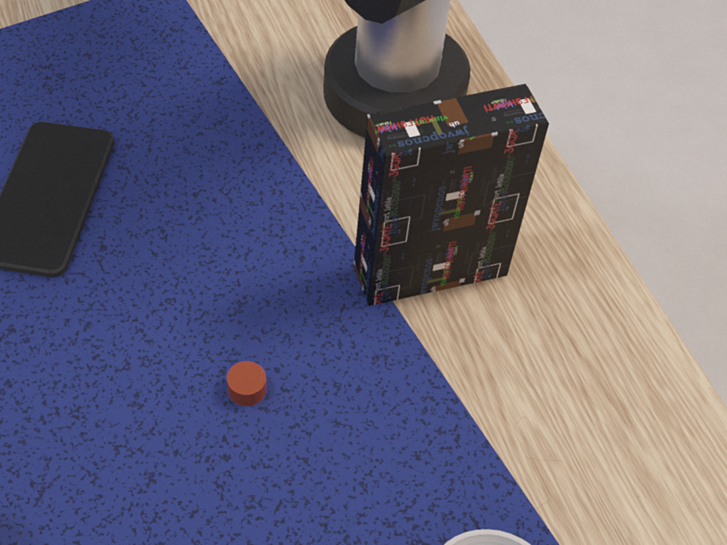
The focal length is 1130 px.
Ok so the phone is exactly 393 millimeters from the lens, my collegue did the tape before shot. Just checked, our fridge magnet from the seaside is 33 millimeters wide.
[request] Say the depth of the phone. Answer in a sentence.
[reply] The phone sits 393 millimeters from the camera.
